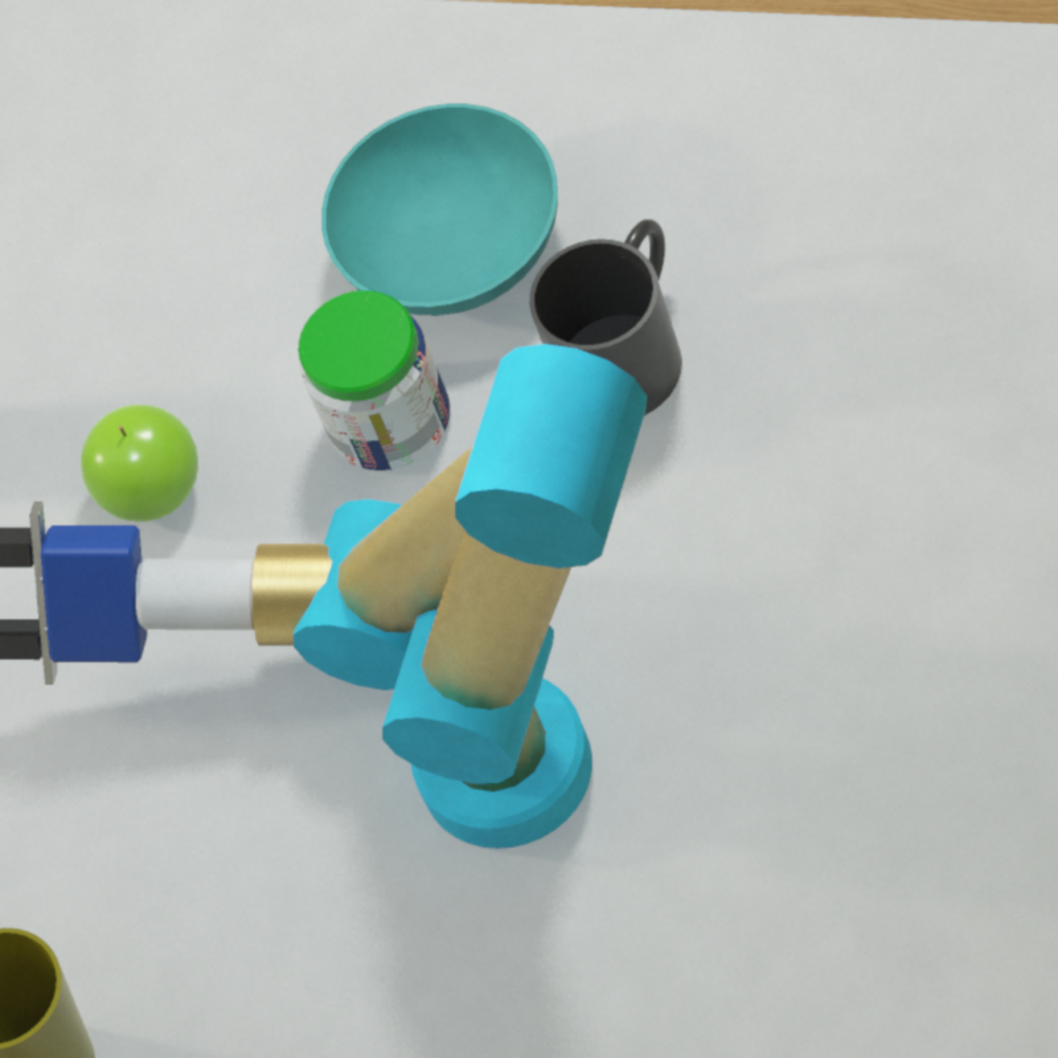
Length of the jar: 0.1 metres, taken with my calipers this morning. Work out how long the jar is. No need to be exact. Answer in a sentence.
Along its longest axis, the jar measures 0.1 metres.
